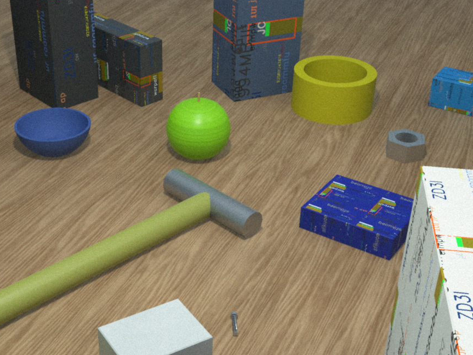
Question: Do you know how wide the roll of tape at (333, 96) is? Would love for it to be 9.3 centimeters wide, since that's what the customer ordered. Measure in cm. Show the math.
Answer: Depth ~ 93.2 cm
Endpoints: (293, 86), (373, 93)
Apparent size = sqrt((373 - 293)**2 + (93 - 86)**2) = 80 px
Focal length ~ 780 px
Real size = depth * apparent size / focal length = 93.2 * 80 / 780 = 9.6 cm
